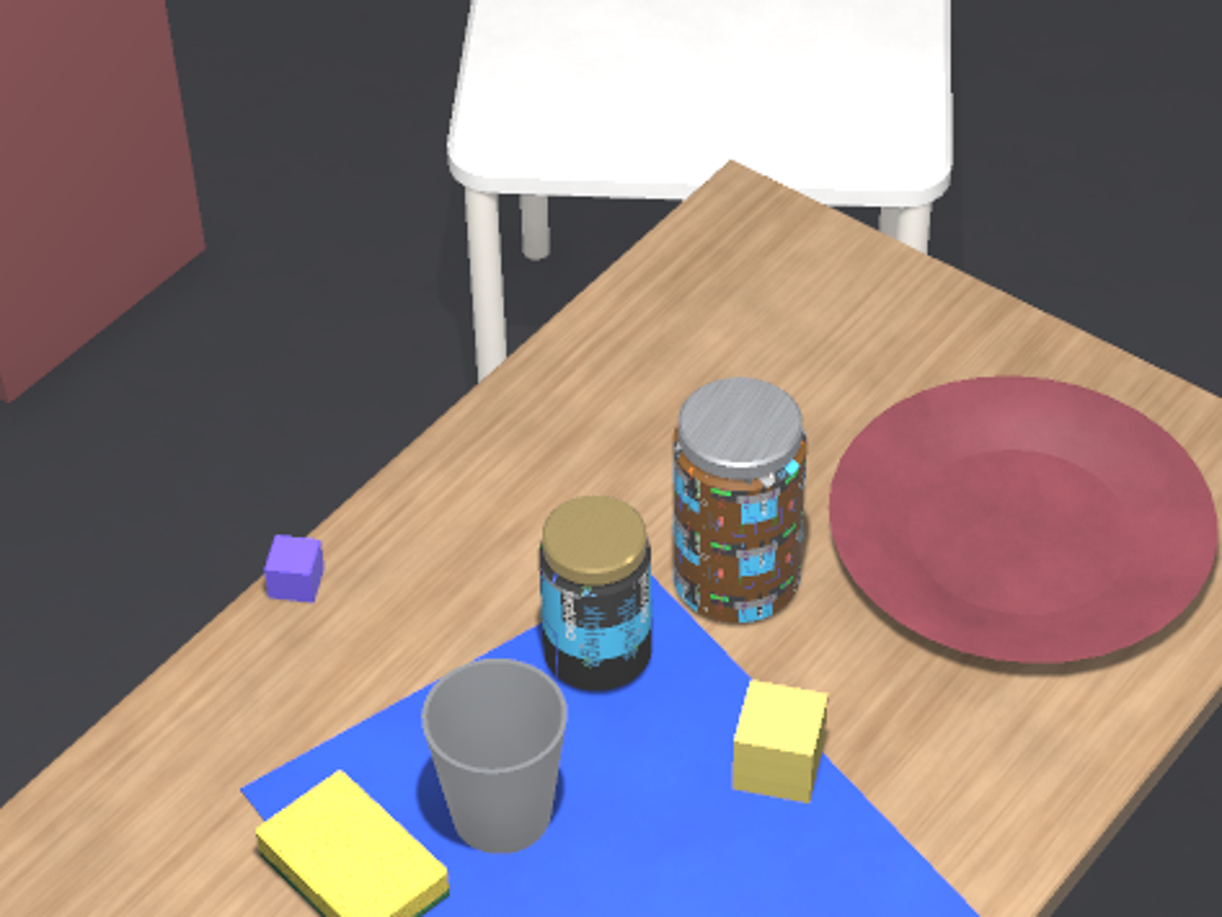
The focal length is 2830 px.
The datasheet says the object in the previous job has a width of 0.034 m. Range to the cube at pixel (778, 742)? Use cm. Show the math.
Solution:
Actual size ≈ 5.1 cm
Edge pixels: (738, 734), (822, 749)
Apparent size = √((822 − 738)² + (749 − 734)²) = 85 px
Distance = focal length × actual size / apparent size = 2830 × 5.1 / 85 = 169.8 cm
